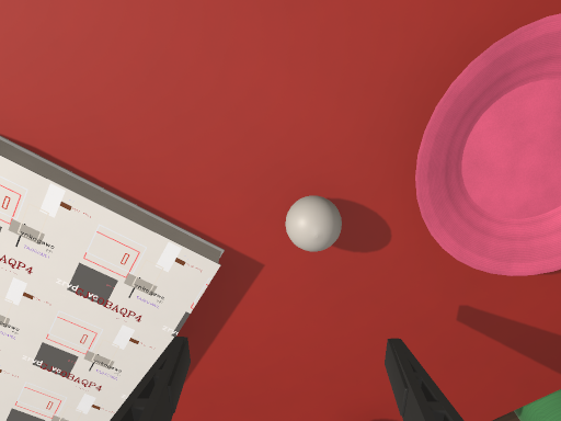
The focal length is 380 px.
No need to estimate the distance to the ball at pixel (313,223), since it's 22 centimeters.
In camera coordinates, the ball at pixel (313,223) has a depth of 22 centimeters.
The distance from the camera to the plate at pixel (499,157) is 23.6 centimeters.
